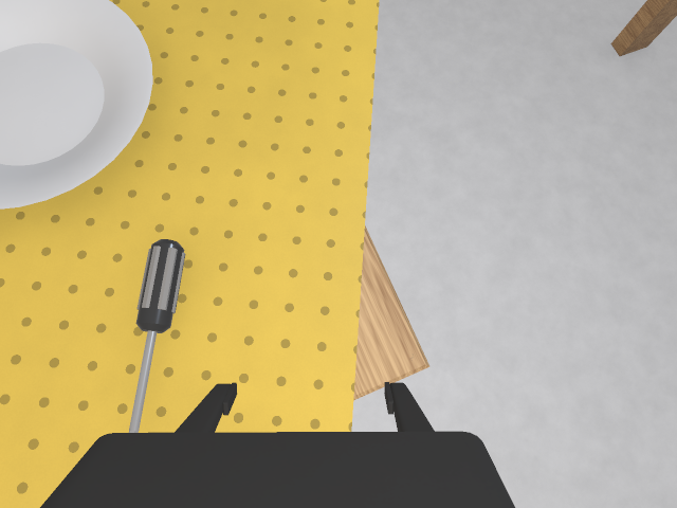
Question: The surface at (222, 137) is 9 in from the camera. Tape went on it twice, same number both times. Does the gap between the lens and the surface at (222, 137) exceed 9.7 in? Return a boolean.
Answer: false

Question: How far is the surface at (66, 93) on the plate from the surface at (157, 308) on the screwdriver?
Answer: roughly 4.8 in

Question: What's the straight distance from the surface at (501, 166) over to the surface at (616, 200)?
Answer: roughly 11.1 in

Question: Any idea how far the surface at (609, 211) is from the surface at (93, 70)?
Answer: roughly 45.7 in

